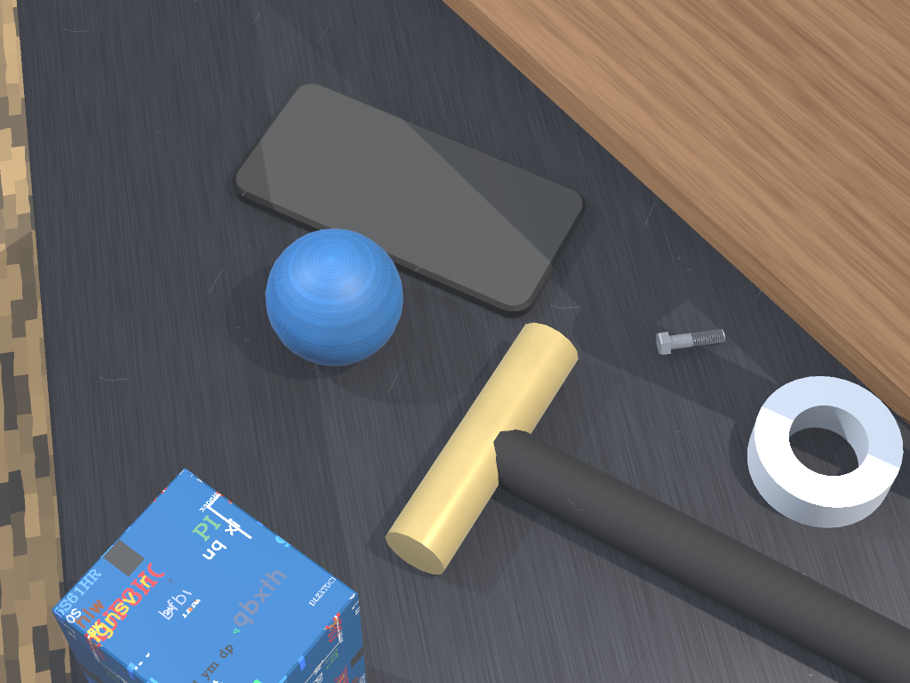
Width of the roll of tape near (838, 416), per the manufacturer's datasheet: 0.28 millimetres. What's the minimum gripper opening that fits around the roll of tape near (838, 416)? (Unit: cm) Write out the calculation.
0.28 millimetres can't be right, so I'll go by the picture.
Depth ≈ 67.4 cm
Opposite edges: (755, 422), (893, 481)
Apparent span = √((893 − 755)² + (481 − 422)²) = 150 px
Focal length ≈ 1690 px
True span = depth × apparent span ÷ focal length = 67.4 × 150 ÷ 1690 = 6.0 cm
